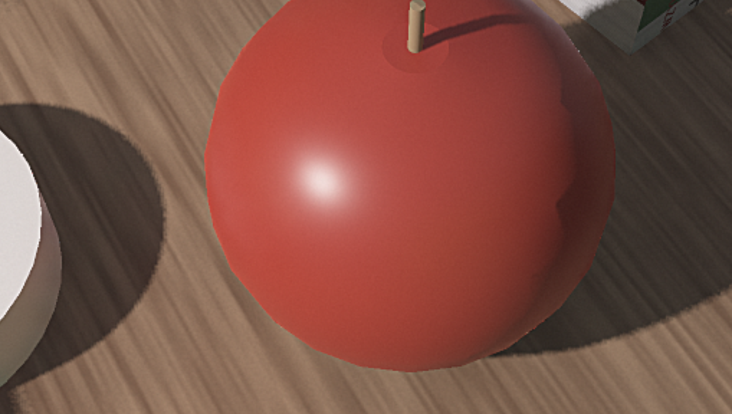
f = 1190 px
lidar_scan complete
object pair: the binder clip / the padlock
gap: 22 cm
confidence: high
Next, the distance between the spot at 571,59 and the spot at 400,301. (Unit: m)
0.052m
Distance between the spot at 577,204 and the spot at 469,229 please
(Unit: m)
0.022m
